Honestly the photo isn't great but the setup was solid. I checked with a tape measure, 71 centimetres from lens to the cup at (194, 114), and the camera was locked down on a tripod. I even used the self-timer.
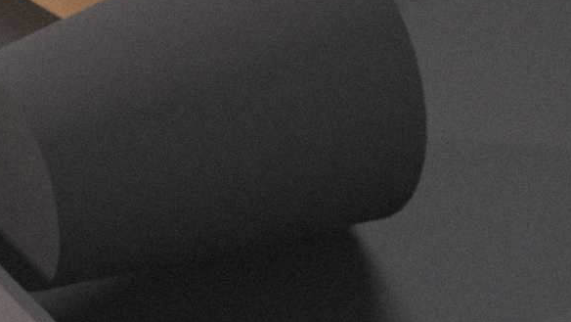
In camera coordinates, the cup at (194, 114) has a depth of 71 centimetres.
